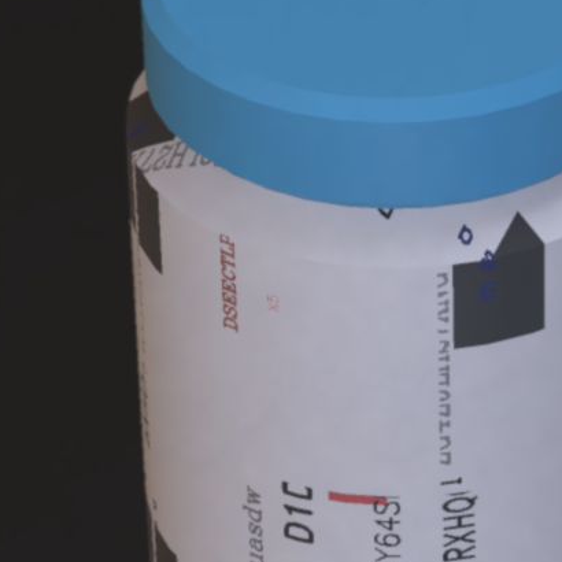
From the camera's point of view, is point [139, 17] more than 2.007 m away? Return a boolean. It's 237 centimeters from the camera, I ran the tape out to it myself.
True.
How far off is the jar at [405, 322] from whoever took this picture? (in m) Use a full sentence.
The camera sees the jar at [405, 322] at a depth of 0.587 m.
